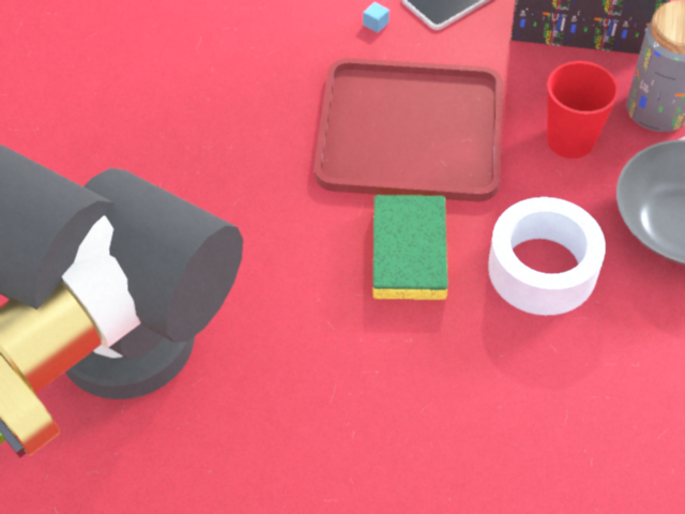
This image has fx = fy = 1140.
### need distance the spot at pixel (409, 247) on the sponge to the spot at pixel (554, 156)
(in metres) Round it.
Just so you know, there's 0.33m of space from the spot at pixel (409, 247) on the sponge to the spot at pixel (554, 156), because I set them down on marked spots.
0.33m

